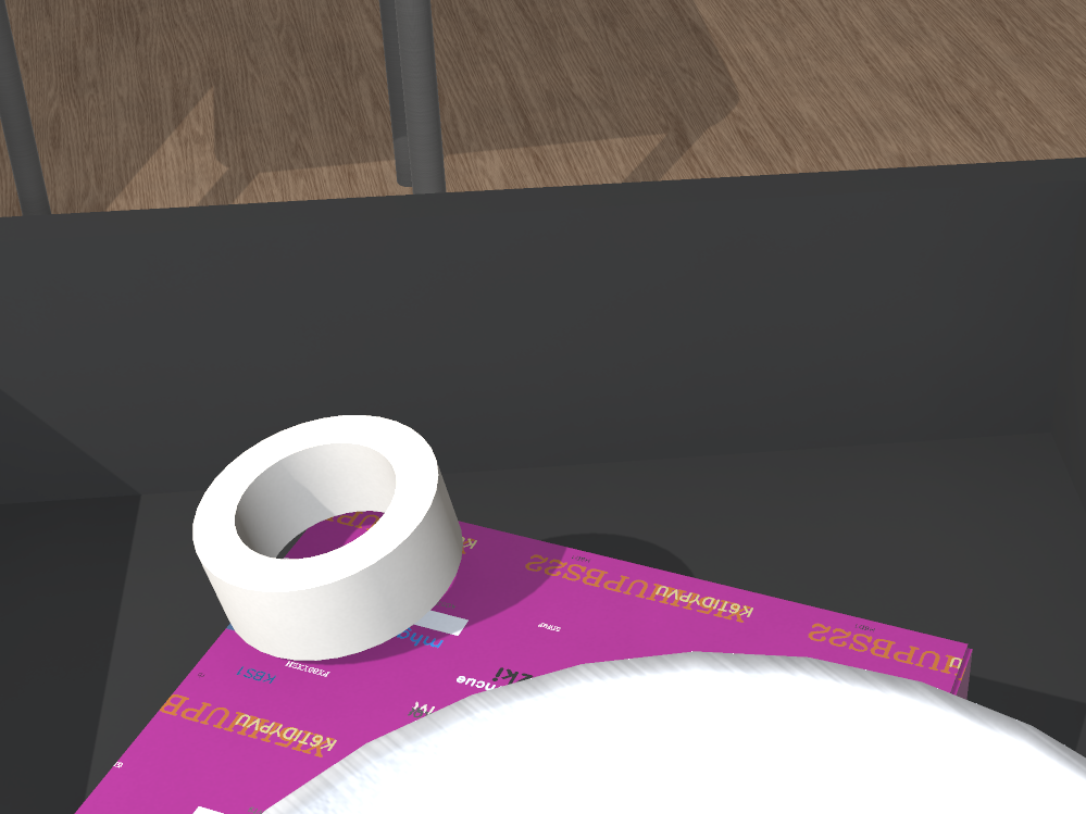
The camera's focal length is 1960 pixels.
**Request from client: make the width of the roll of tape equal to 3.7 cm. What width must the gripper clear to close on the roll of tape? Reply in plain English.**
4.7 cm or so.

